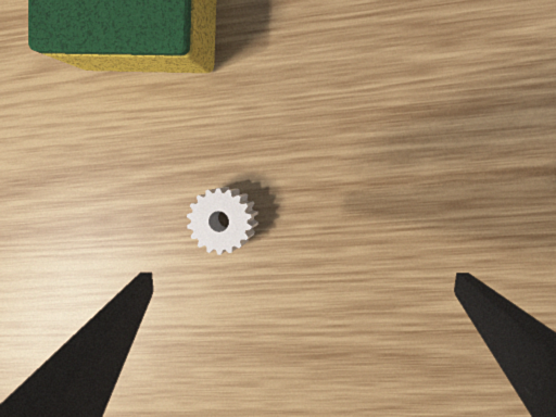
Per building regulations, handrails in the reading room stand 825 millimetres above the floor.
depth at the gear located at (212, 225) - 203 millimetres
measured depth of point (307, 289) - 212 millimetres
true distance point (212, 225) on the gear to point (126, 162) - 55 millimetres
